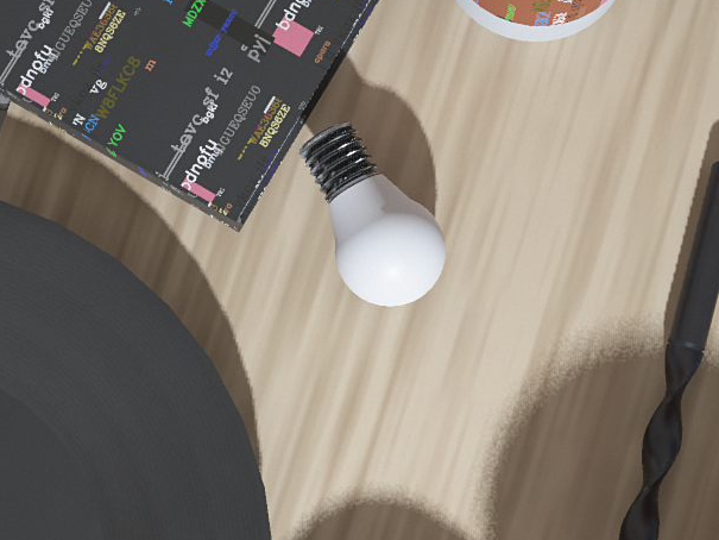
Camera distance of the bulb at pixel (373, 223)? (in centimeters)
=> The depth is 55.8 cm.
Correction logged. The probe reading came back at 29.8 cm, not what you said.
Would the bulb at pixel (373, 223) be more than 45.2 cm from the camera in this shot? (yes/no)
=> No
